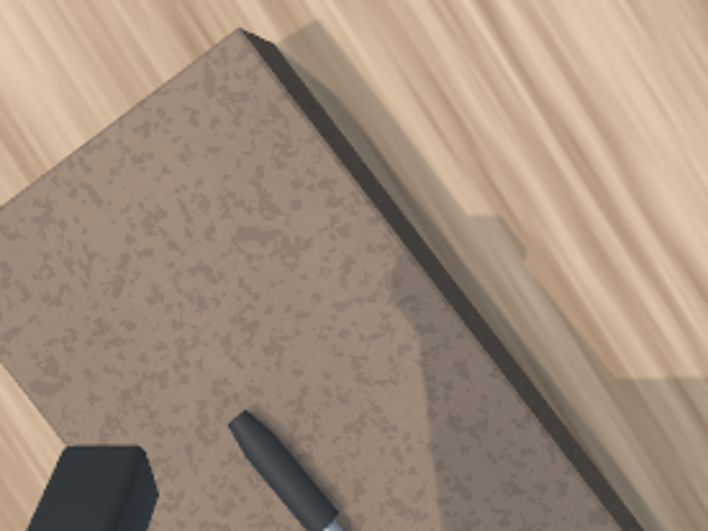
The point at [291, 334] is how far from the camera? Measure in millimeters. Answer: 198
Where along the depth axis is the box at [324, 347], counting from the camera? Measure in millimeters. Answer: 197
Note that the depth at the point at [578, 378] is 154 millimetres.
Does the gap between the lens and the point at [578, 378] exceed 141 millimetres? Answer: Yes.
